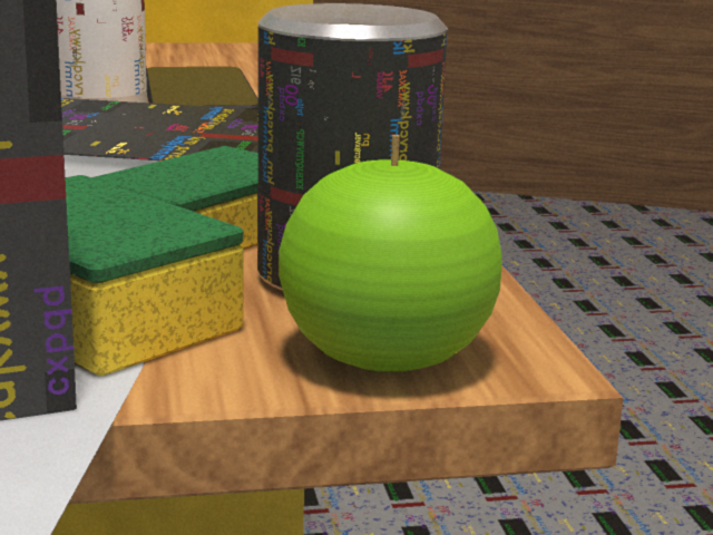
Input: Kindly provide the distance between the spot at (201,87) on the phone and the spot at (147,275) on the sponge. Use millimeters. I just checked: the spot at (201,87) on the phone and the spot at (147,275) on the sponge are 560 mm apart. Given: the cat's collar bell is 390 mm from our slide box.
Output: 560 mm.
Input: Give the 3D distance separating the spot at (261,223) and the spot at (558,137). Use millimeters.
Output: 3892 mm.
